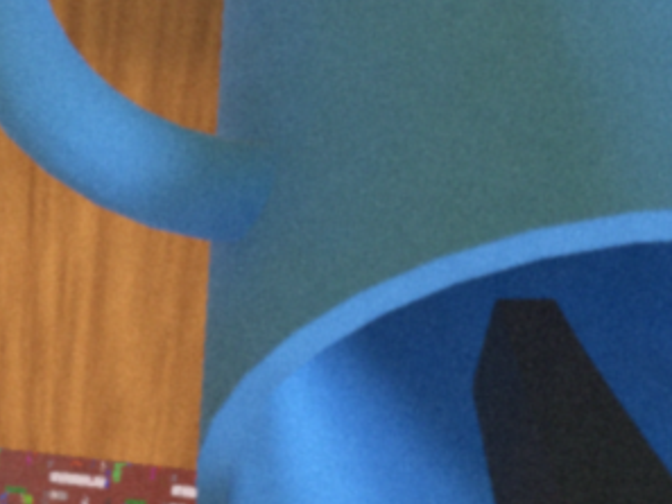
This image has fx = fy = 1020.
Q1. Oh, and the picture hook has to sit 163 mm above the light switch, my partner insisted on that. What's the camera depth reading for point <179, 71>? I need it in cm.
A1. 19.9 cm.

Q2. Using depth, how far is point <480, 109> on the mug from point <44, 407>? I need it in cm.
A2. 22.7 cm.

